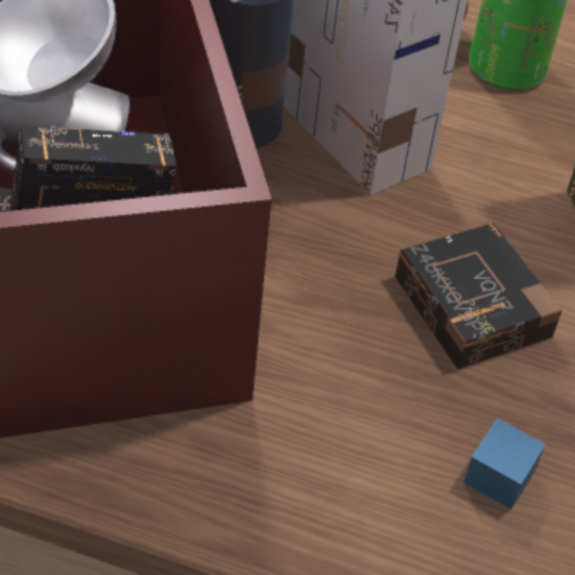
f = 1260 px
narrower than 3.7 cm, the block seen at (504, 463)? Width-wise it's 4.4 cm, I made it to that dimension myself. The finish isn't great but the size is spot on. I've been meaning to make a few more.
no
